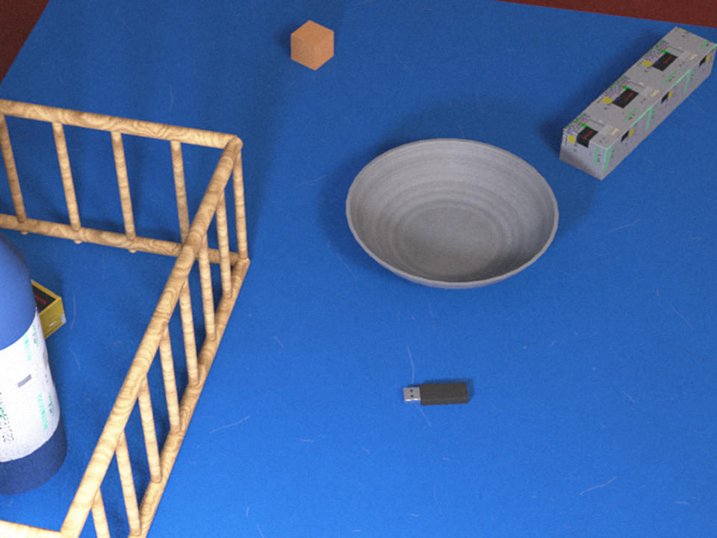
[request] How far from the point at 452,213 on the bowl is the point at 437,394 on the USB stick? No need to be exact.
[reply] That's roughly 0.2 m.
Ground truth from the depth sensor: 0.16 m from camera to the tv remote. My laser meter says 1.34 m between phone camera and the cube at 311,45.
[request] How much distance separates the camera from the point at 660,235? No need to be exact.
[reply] Depth: 1.21 m.
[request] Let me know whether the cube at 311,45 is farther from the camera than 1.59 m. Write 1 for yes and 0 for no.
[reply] 0
